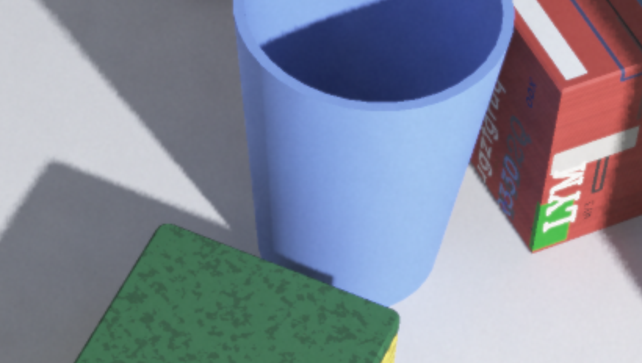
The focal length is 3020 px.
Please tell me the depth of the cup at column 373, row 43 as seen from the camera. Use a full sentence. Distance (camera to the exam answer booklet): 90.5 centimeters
The distance from the camera to the cup at column 373, row 43 is 86.5 centimeters.
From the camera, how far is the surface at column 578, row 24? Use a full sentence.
The z-distance from the camera to the surface at column 578, row 24 is 85 centimeters.
